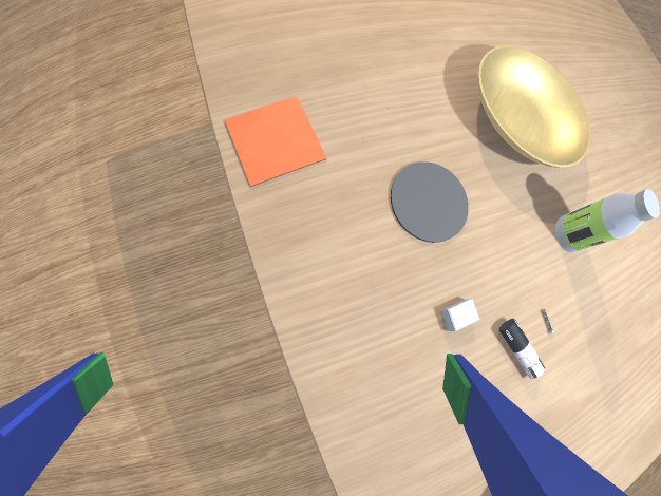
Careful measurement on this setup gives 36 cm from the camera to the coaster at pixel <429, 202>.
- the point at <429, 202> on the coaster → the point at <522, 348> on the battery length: 17.6 cm
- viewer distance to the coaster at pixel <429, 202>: 36 cm
